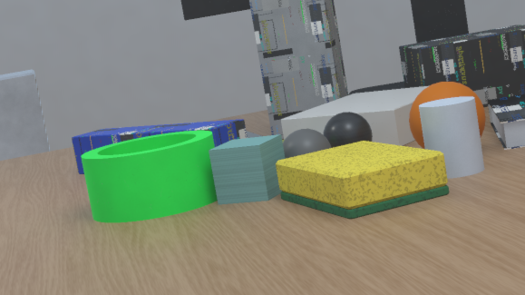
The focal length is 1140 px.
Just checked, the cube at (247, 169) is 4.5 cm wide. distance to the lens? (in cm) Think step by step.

Real span ~ 4.5 cm, as given
Edges: (213, 174), (275, 167)
Span in the image = sqrt((275 - 213)**2 + (174 - 167)**2) = 62 px
Distance from the camera = focal length * real span / span in the image = 1140 * 4.5 / 62 = 82.7 cm
